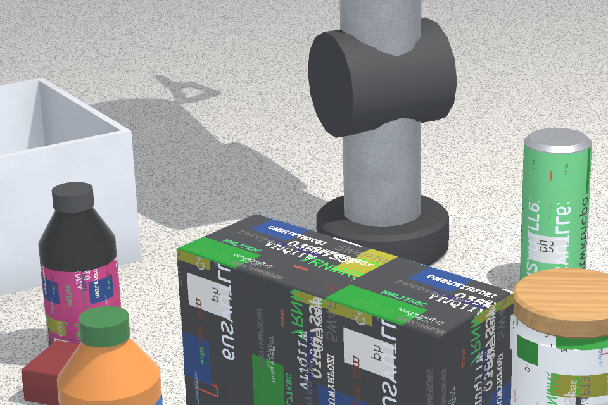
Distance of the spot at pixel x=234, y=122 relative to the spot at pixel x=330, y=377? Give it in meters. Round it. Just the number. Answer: 0.95
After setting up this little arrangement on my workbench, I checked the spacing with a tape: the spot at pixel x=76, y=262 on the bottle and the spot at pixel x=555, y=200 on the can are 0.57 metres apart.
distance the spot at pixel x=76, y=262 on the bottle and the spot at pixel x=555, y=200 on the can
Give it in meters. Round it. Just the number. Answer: 0.57
